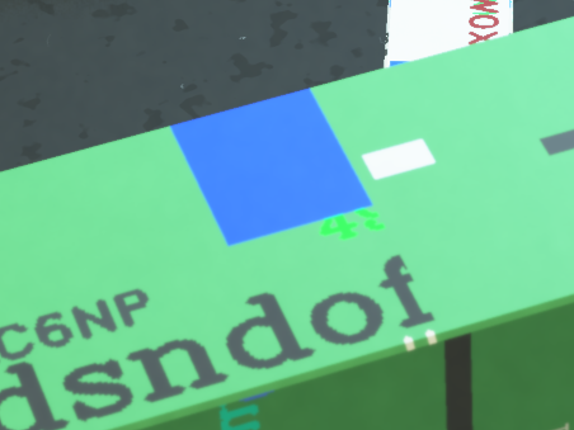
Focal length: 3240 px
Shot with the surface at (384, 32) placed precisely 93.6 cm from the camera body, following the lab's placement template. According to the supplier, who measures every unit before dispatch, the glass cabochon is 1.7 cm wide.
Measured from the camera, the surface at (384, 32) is 93.6 cm away.
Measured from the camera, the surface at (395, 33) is 81.6 cm away.
